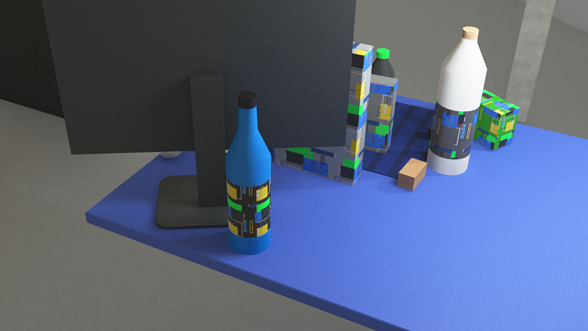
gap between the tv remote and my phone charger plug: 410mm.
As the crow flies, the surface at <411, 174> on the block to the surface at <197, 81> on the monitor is 487mm.
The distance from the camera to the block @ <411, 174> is 1349mm.
